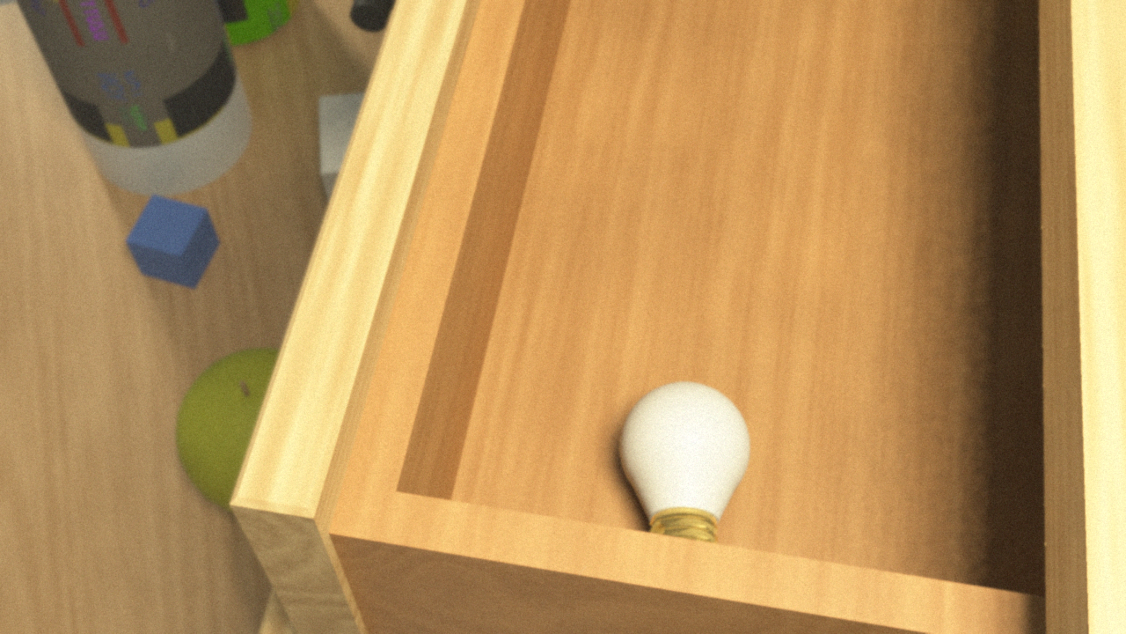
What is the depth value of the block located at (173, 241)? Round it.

About 0.66 meters.

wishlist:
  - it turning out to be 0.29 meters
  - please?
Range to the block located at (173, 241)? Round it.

The block located at (173, 241) sits about 0.66 meters away.

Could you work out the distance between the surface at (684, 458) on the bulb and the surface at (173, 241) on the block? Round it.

About 0.48 meters.

